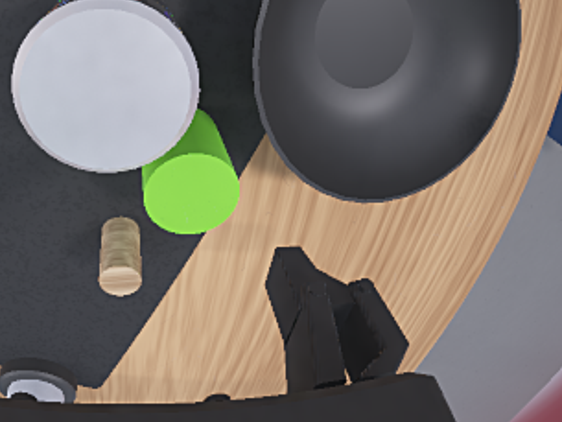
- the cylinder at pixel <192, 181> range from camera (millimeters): 232
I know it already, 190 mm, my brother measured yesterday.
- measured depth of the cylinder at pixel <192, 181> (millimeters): 190
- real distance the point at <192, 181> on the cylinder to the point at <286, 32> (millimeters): 90
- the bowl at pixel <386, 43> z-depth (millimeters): 237
